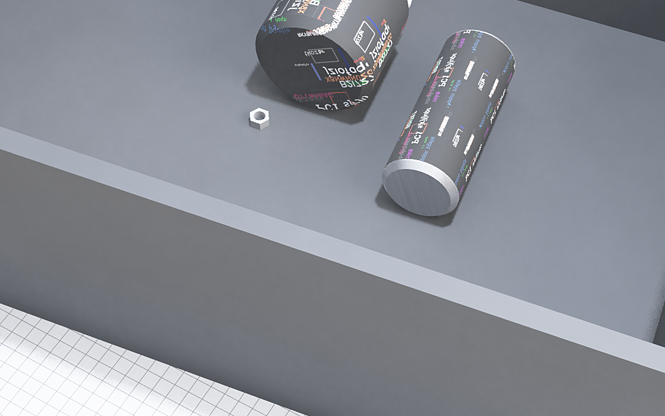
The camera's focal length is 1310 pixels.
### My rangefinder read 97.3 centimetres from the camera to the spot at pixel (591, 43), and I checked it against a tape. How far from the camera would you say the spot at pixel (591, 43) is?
97.3 centimetres

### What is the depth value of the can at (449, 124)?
about 85.4 centimetres

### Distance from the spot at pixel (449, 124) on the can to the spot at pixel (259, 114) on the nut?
about 14.5 centimetres

